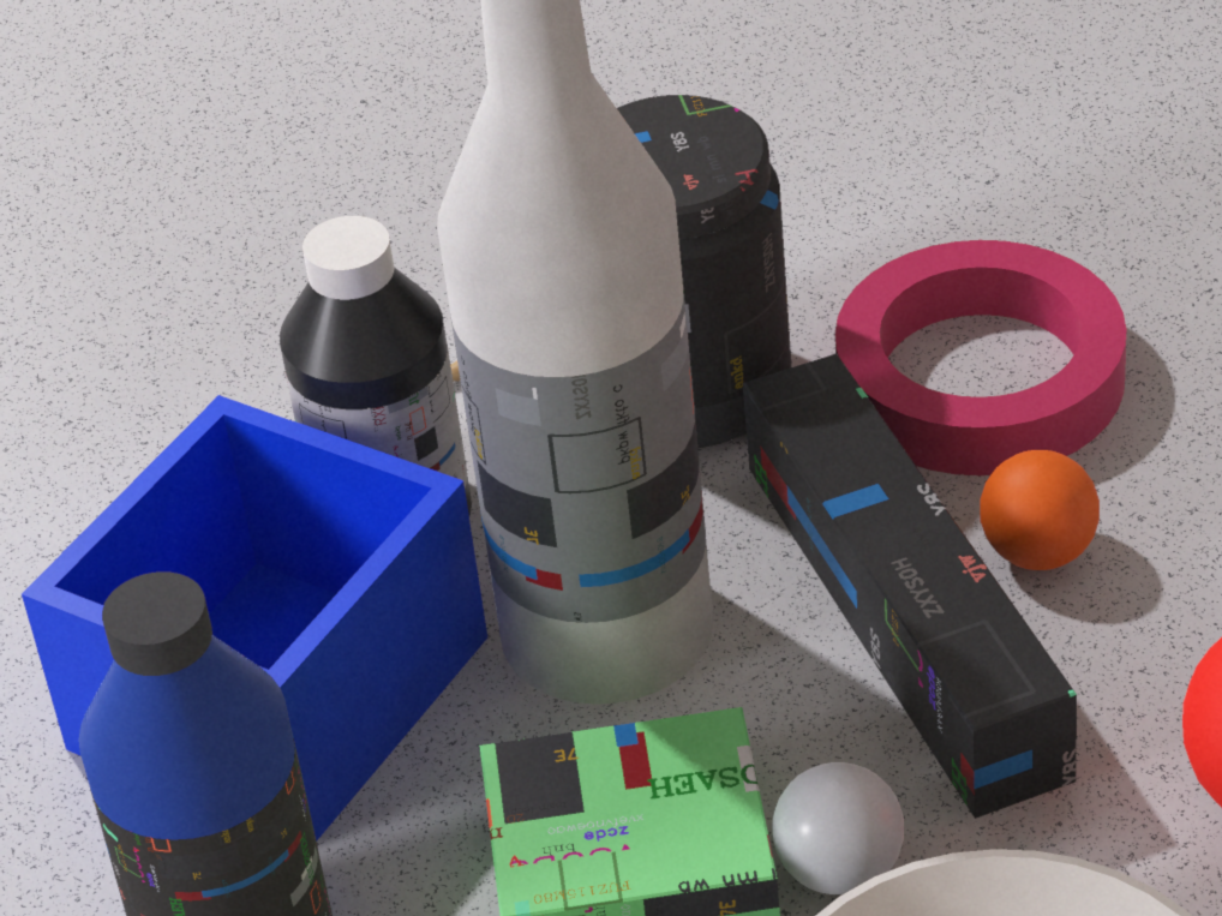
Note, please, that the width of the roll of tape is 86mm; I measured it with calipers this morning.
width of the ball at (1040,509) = 34mm.
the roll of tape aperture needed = 86mm.
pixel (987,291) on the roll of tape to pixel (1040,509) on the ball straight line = 124mm.
